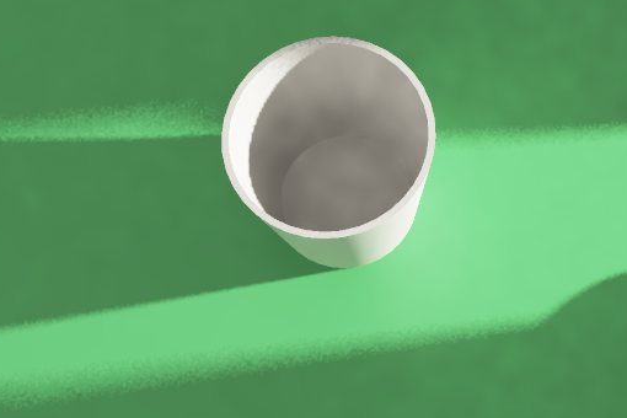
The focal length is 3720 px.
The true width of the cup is 0.1m.
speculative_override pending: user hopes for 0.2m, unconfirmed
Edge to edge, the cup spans 0.1m.
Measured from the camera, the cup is 1.67m away.
